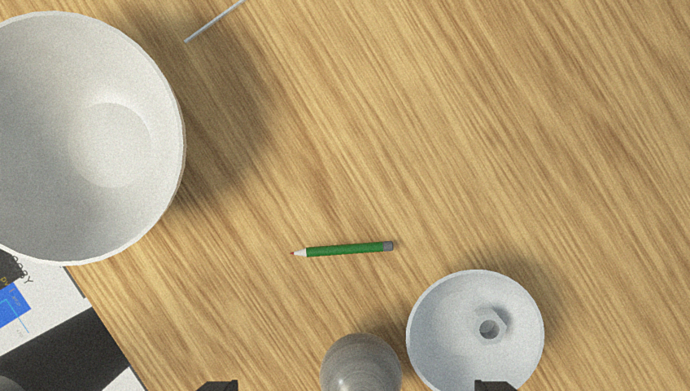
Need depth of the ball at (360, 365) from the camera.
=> Maybe 30.5 centimeters.
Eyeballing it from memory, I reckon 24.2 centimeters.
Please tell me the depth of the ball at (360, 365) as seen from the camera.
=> That's 30.5 centimeters.
